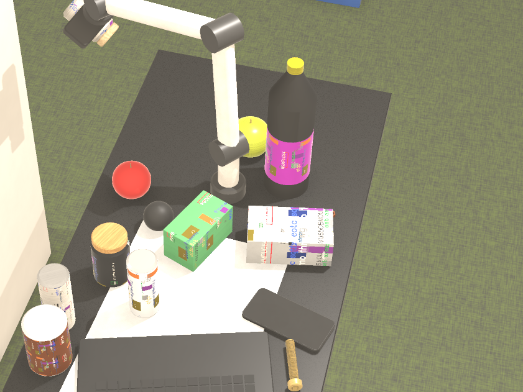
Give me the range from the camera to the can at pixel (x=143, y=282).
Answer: 1.95m.
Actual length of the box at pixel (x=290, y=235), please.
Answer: 0.15m.
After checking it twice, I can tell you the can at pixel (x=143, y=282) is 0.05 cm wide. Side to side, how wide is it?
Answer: It looks closer to 0.05m, so I'd double-check that 0.05 cm.
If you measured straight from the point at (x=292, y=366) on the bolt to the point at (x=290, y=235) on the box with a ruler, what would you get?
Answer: 0.26m.
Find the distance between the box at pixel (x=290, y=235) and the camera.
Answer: 2.1m.
